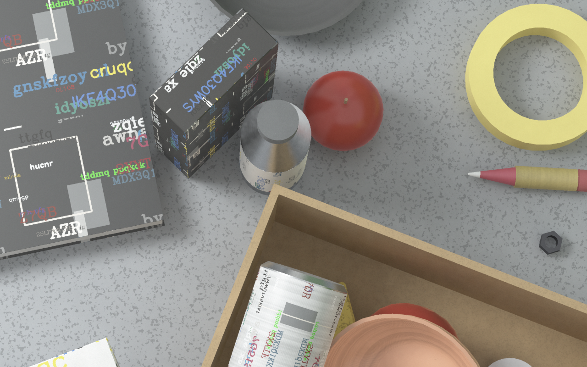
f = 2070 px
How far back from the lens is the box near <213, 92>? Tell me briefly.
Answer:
It's roughly 1.48 m from the lens.
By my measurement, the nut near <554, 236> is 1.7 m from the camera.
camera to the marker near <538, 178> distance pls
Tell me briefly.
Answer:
1.7 m from the camera.
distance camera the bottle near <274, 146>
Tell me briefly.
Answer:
The camera is 1.57 m from the bottle near <274, 146>.
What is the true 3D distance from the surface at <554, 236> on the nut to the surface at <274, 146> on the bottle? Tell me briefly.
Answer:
Straight line: 0.27 m.
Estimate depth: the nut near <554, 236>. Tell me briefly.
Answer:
1.7 m, as you mentioned.
